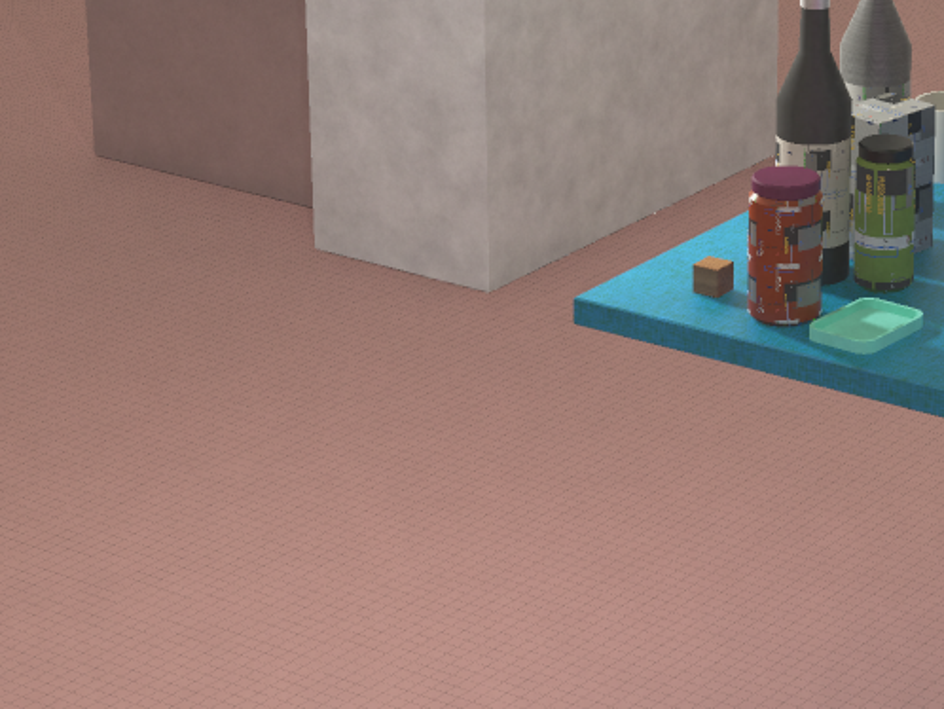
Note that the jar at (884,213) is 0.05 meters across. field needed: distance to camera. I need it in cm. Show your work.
Physical size = 5.0 cm, as given
Edges: (854, 213), (913, 214)
Apparent size = sqrt((913 - 854)^2 + (214 - 213)^2) = 59 px
Focal length: about 3300 px
Distance from the camera = focal length * physical size / apparent size = 3300 * 5.0 / 59 = 279.7 cm
